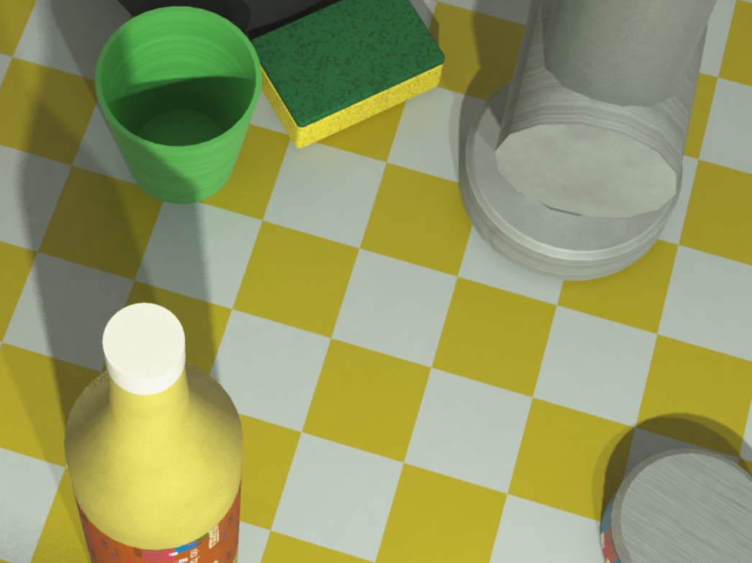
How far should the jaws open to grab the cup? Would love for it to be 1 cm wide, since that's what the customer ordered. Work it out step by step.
Distance ≈ 93.7 cm
Edge pixels: (113, 133), (260, 67)
Size in the image = sqrt((260 - 113)^2 + (133 - 67)^2) = 161 px
Focal length ≈ 1790 px
True size = distance * size in the image / focal length = 93.7 * 161 / 1790 = 8.4 cm
